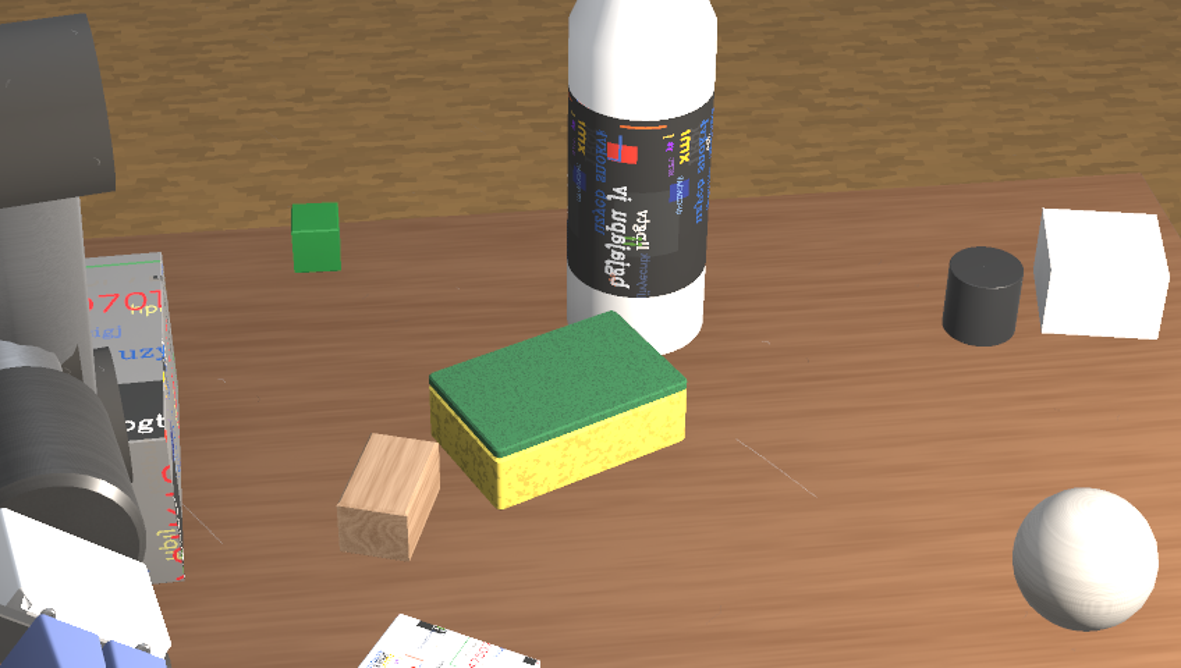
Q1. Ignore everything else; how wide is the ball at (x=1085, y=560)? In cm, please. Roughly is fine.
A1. 7 cm

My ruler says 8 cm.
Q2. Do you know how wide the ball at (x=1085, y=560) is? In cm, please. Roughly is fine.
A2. The stated value is 8 cm.

